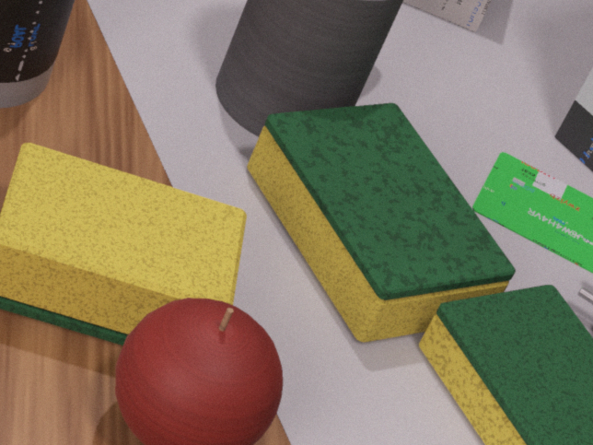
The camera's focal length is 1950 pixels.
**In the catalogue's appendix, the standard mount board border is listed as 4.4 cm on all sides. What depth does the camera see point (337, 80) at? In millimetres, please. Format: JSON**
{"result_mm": 888}

